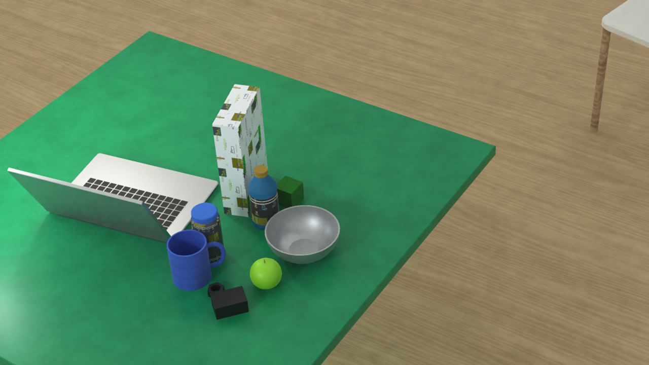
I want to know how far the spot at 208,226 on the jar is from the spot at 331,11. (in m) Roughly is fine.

My estimate is 2.6 meters.

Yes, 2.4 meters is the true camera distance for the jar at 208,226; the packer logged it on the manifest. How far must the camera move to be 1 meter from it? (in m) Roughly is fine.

That would be 1.4 meters.

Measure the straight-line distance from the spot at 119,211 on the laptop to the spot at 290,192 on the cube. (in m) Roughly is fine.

0.4 meters

